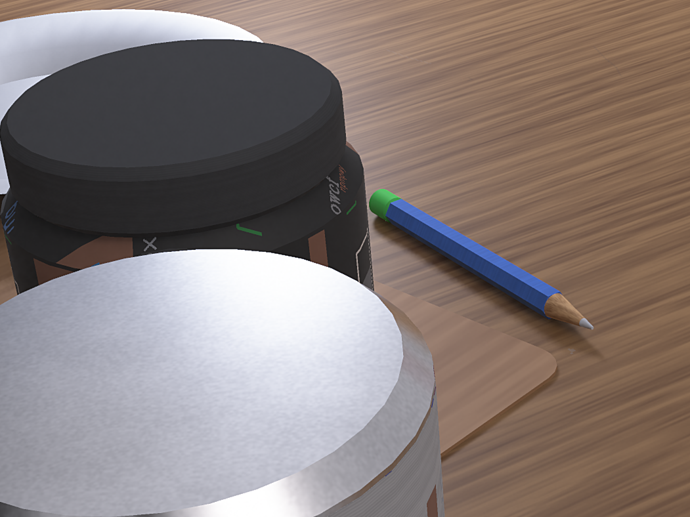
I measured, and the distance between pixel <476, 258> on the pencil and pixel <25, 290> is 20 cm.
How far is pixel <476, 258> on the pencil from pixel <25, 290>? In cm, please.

20 cm

